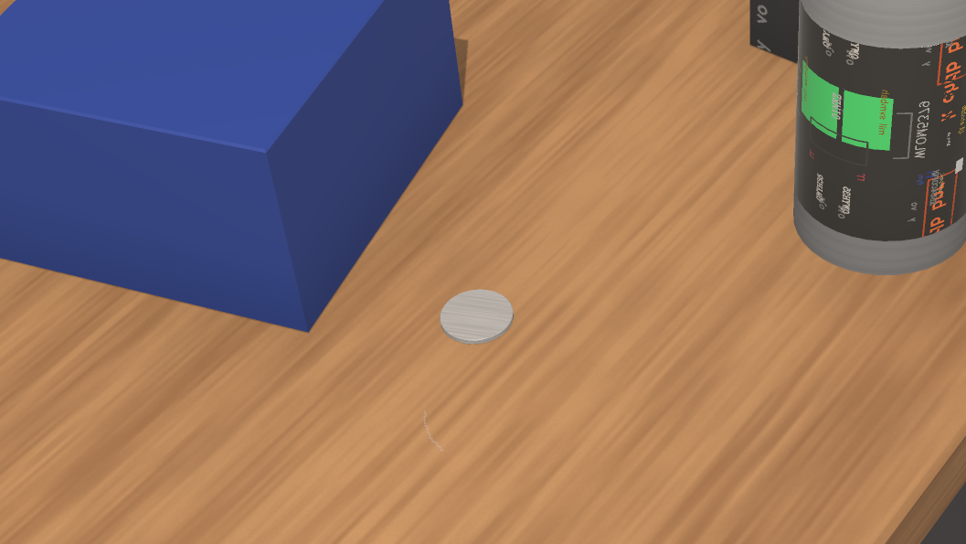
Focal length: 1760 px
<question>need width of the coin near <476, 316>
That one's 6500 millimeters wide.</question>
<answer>That 6500 millimeters doesn't fit this picture. I'd estimate 24 millimeters.</answer>
